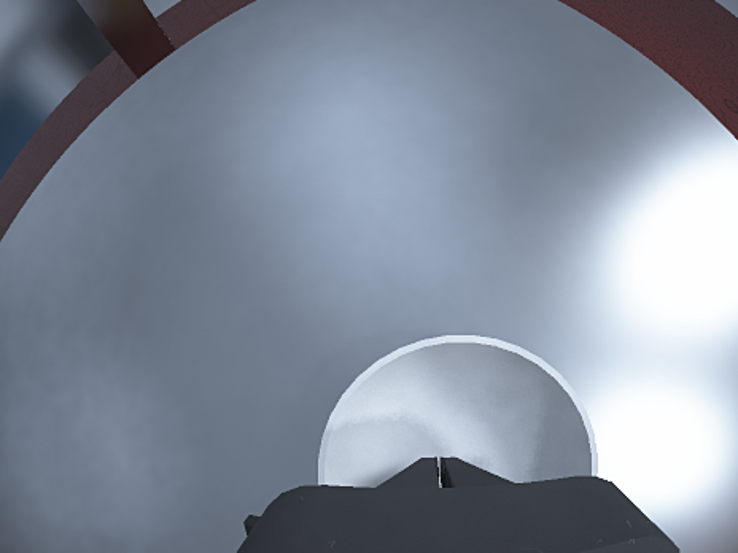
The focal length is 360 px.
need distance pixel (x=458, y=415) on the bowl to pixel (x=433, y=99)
21.3cm.
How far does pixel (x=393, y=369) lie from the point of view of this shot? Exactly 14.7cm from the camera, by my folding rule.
14.7cm.
